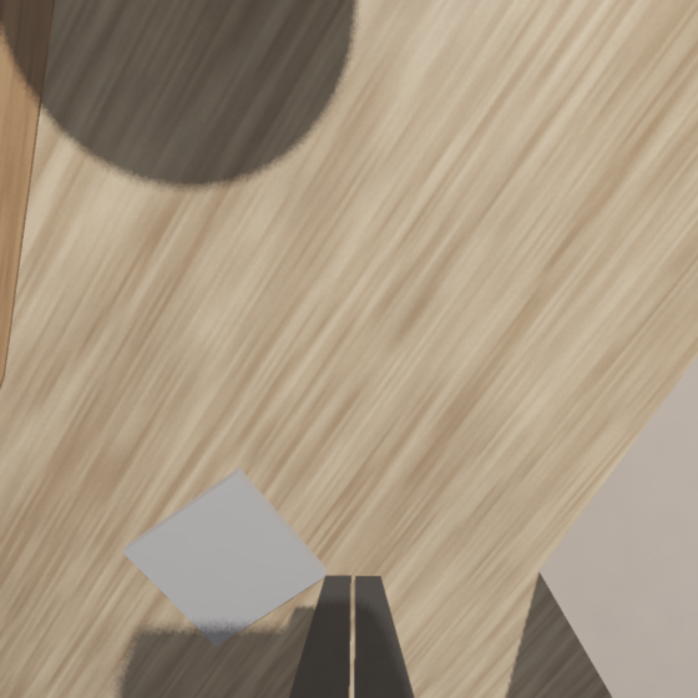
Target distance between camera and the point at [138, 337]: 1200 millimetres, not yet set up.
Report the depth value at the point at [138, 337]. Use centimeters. 15.3
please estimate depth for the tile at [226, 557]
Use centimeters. 16.8
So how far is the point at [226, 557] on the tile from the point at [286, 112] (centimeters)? 13.7
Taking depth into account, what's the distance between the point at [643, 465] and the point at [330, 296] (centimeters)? 10.9
